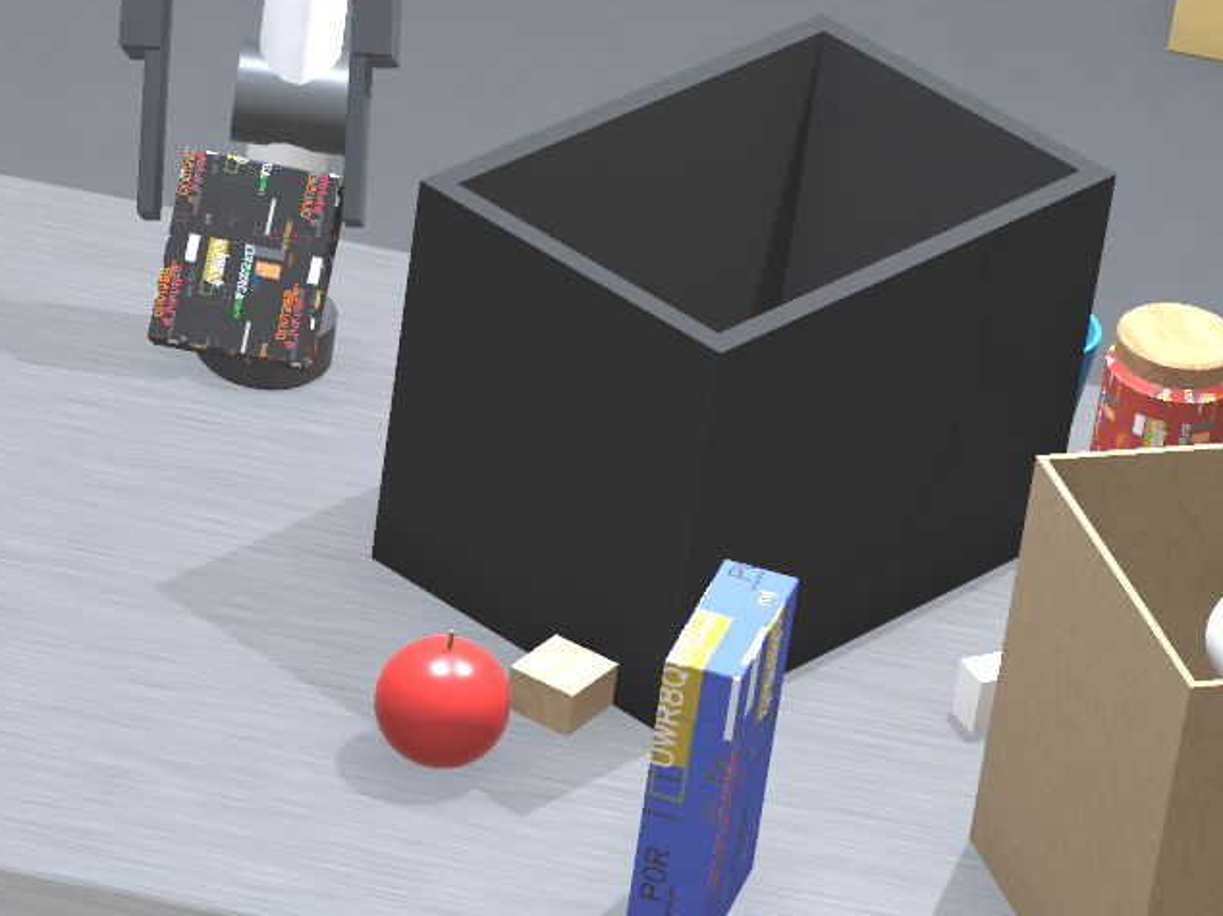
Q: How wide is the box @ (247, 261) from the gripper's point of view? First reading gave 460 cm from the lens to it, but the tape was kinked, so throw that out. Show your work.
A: Depth ≈ 364.5 cm
Edges: (166, 244), (328, 276)
Size in the image = sqrt((328 - 166)^2 + (276 - 244)^2) = 165 px
Focal length ≈ 8190 px
Actual size = depth * size in the image / focal length = 364.5 * 165 / 8190 = 7.3 cm
